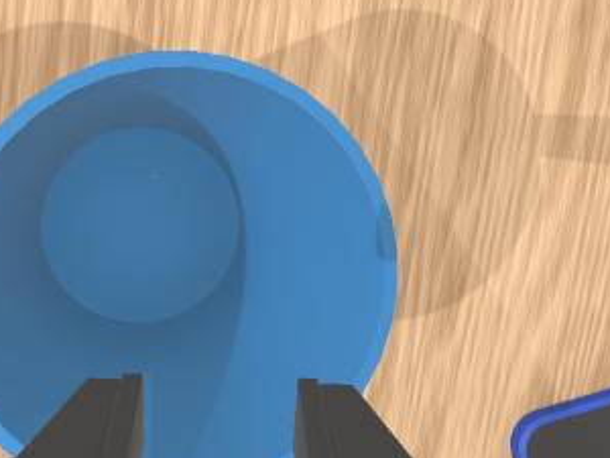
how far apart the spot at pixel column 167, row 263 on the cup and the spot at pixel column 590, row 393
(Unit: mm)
160
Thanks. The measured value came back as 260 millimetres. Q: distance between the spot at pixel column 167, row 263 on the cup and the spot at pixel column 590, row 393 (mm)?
260
